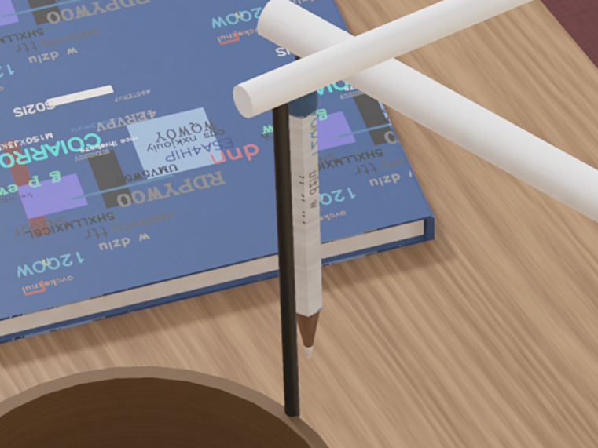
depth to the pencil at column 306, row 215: 924 millimetres
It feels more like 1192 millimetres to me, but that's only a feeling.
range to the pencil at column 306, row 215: 924 millimetres
